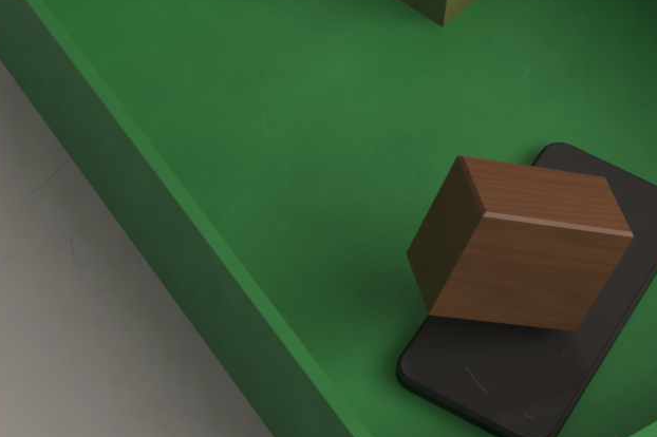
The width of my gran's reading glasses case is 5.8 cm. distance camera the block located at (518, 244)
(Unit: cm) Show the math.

Physical size ≈ 8.4 cm
Opposite edges: (419, 231), (618, 261)
Size in pixels = √((618 - 419)² + (261 - 231)²) = 201 px
Focal length ≈ 2010 px
Distance from the camera = focal length · physical size / size in pixels = 2010 · 8.4 / 201 = 84.0 cm
